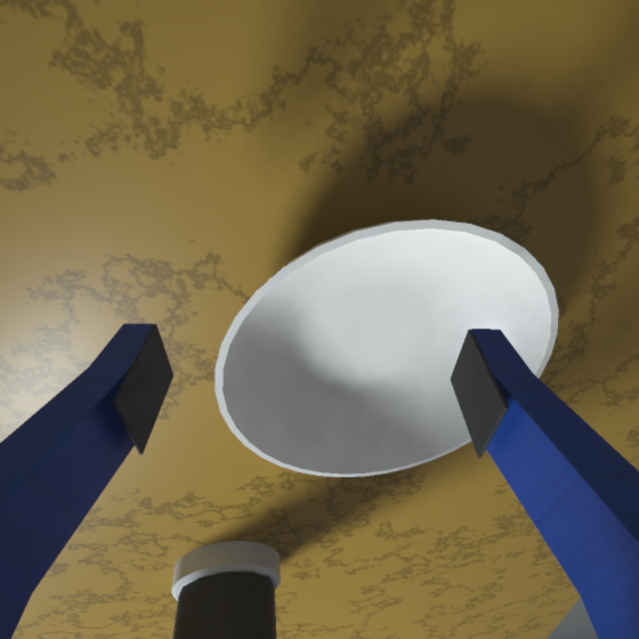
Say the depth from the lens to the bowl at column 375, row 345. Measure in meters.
0.191 meters
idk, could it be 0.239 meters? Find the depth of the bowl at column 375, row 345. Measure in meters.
0.191 meters
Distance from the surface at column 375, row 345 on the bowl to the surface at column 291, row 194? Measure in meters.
0.087 meters
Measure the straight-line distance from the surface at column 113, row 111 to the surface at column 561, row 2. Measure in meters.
0.147 meters
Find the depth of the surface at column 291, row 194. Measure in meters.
0.143 meters
